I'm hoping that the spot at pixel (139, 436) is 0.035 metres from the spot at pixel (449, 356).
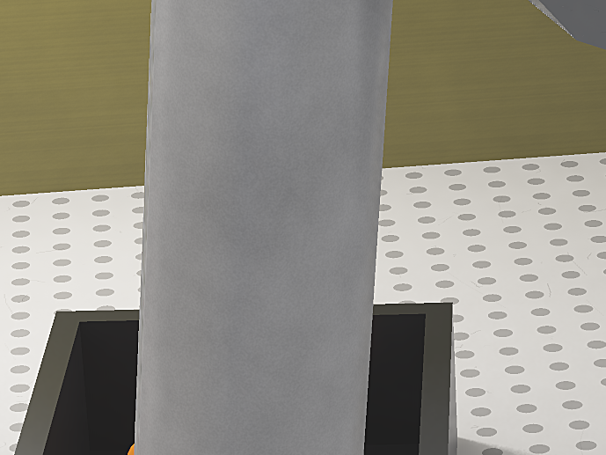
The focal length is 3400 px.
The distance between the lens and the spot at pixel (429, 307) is 1.697 metres.
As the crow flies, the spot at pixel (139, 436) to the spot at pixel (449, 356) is 0.543 metres.
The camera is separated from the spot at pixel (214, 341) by 1.076 metres.
